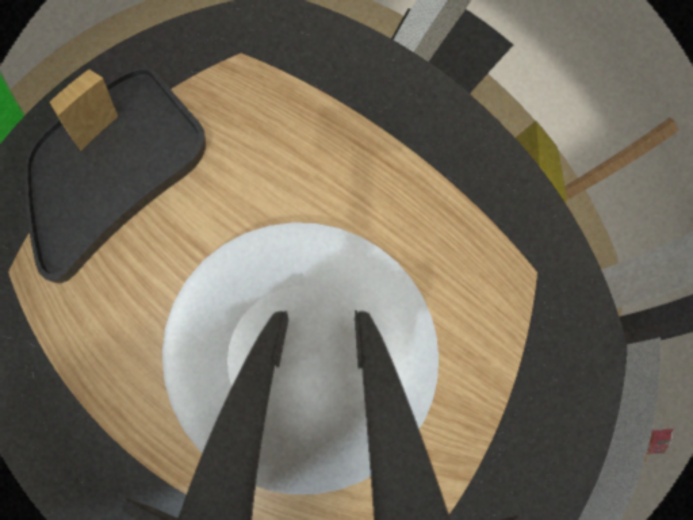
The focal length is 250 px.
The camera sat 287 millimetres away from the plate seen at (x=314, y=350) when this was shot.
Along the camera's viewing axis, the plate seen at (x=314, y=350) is 287 millimetres out.
